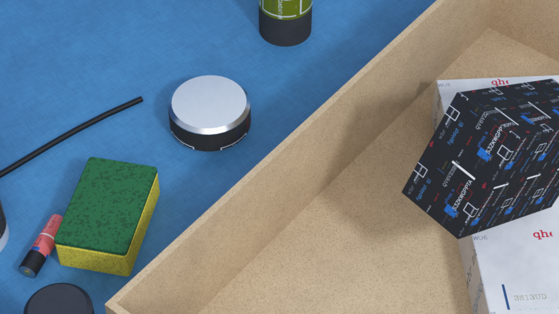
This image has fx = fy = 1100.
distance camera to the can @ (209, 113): 111.7 cm
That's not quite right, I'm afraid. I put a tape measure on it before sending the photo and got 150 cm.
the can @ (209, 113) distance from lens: 150 cm
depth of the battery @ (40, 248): 137.5 cm
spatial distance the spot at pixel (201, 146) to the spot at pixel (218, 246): 24.6 cm
